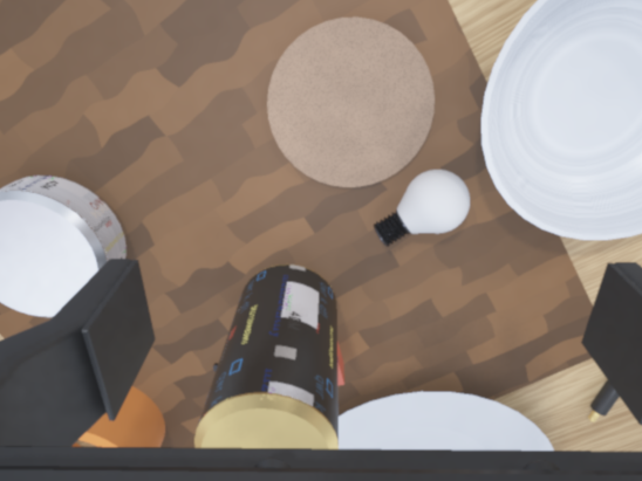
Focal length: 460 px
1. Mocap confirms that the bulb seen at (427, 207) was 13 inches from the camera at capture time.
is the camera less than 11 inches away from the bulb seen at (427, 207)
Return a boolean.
False
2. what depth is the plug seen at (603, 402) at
18 inches.
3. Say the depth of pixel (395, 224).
14 inches.
